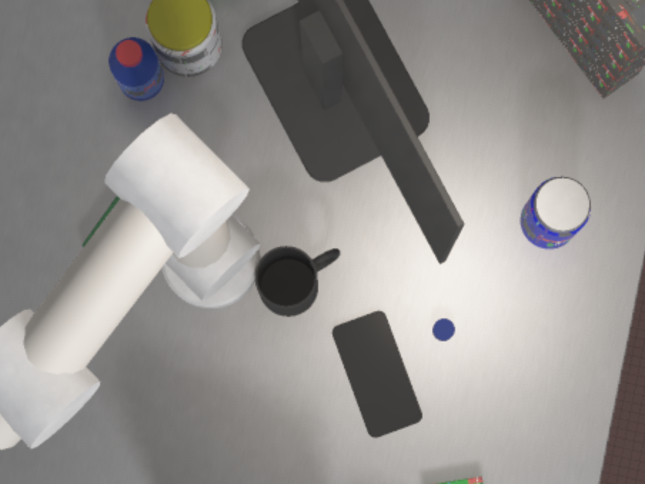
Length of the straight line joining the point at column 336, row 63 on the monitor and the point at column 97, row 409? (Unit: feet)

I get 1.8ft.

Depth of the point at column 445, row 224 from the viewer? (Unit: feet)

It's about 6.5ft away.

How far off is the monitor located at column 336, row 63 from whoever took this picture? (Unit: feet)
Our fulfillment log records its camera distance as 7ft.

The stated value is 7ft.

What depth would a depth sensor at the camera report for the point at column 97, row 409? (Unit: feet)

It's 7.7ft away.

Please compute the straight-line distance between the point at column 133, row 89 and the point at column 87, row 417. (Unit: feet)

Straight line: 1.3ft.

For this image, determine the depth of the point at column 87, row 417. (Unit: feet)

The depth is 7.7ft.

